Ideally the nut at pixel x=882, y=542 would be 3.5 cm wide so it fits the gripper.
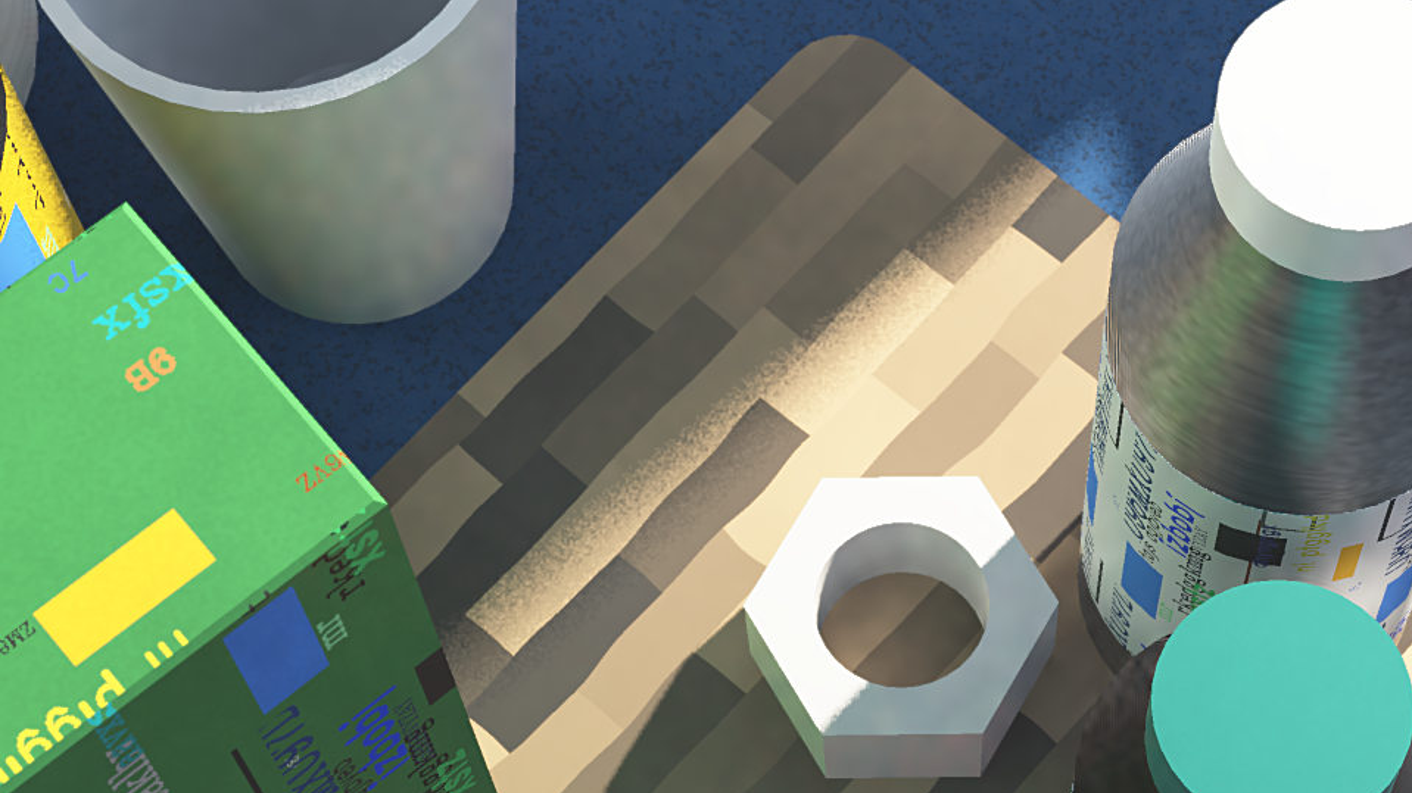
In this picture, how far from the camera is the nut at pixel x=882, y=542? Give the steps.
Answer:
Actual span ≈ 4.3 cm
Edge pixels: (747, 630), (1056, 625)
Span in pixels = √((1056 - 747)² + (630 - 625)²) = 309 px
Focal length ≈ 3520 px
Depth = focal length × actual span / span in pixels = 3520 × 4.3 / 309 = 49.0 cm
